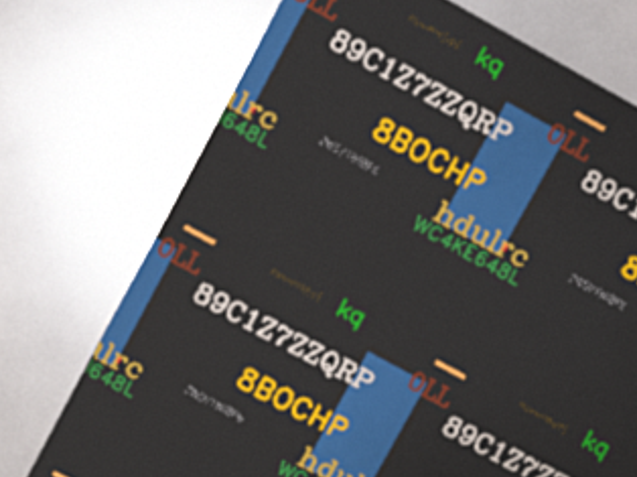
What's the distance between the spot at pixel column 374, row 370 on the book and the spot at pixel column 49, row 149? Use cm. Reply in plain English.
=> Roughly 10.4 cm in a straight line.
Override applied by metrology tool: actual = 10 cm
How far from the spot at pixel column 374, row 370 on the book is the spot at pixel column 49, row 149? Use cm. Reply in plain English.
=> Based on your figure, 10 cm.
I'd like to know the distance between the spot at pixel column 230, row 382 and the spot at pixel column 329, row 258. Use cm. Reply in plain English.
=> It comes to 3.6 cm.
